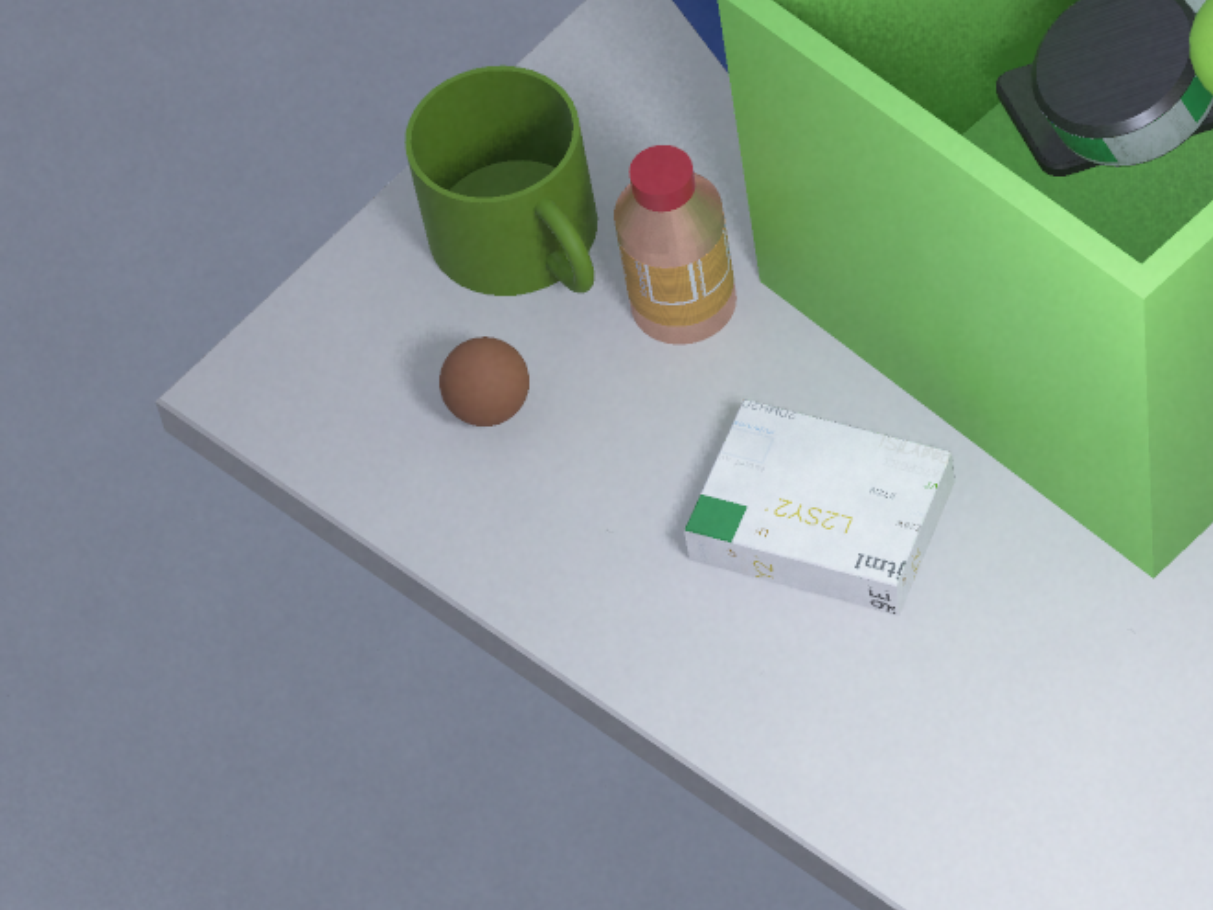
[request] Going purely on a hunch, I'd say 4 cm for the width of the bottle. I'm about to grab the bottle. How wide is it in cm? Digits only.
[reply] 5
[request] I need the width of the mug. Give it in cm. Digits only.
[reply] 8
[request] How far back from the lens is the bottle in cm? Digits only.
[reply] 210
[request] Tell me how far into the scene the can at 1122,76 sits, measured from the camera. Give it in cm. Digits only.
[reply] 207
